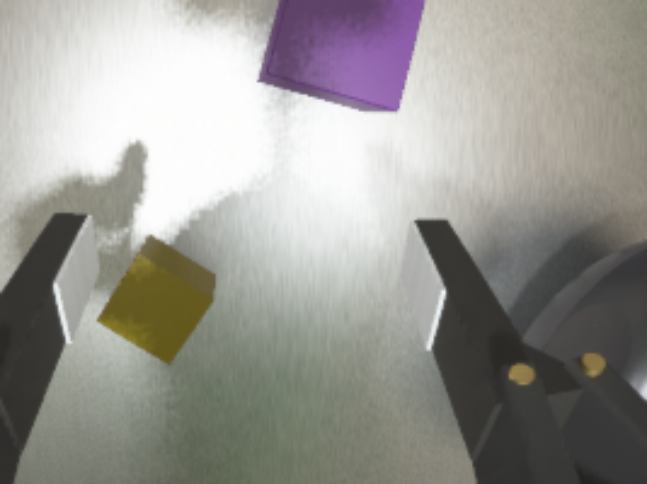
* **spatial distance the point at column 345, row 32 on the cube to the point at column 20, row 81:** 0.15 meters
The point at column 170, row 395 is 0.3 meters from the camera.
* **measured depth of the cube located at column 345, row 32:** 0.21 meters
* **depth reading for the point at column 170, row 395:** 0.3 meters
